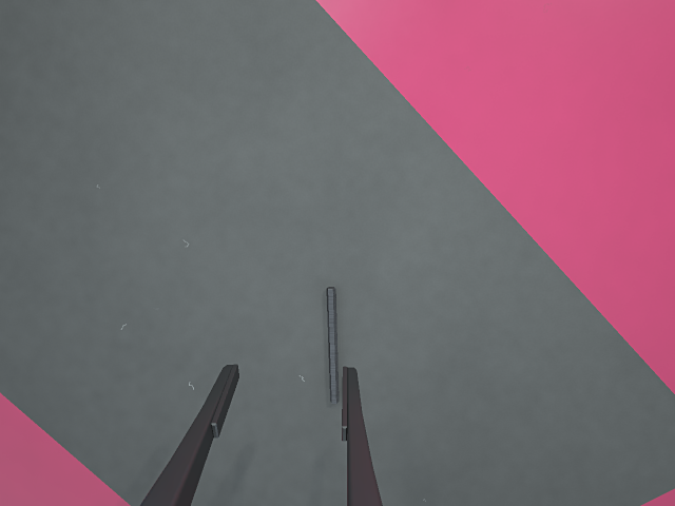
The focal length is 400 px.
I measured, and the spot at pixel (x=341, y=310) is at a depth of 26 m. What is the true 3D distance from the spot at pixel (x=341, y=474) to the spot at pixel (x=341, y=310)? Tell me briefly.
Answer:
About 0.098 m, straight-line.
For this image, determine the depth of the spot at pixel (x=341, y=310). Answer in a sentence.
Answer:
Roughly 0.191 m. The 26 m figure must have the wrong number or unit.
